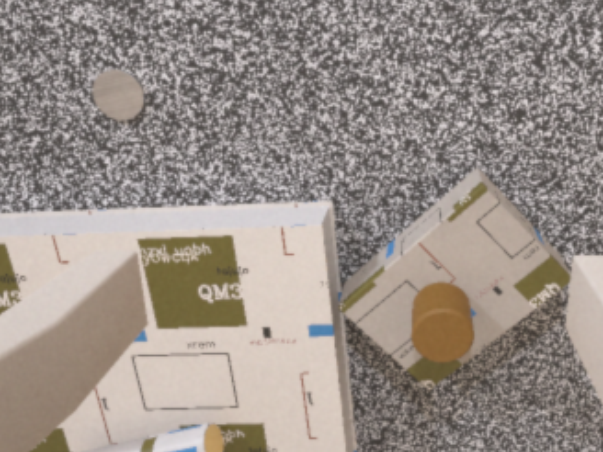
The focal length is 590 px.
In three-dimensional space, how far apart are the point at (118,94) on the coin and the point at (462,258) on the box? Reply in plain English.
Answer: Straight-line distance, the point at (118,94) on the coin to the point at (462,258) on the box: 0.16m.
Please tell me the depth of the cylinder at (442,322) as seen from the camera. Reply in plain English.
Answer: The cylinder at (442,322) sits 0.223m from the camera.
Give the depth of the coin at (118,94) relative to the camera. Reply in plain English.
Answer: The distance between the lens and the coin at (118,94) is 0.265m.
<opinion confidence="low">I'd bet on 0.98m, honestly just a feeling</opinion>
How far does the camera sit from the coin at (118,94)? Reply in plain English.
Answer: The coin at (118,94) has a depth from the camera of 0.265m.
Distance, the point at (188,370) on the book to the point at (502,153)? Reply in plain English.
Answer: The point at (188,370) on the book and the point at (502,153) are 0.169m apart.
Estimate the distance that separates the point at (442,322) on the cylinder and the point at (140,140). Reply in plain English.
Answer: Going straight from the point at (442,322) on the cylinder to the point at (140,140) covers 0.152m.
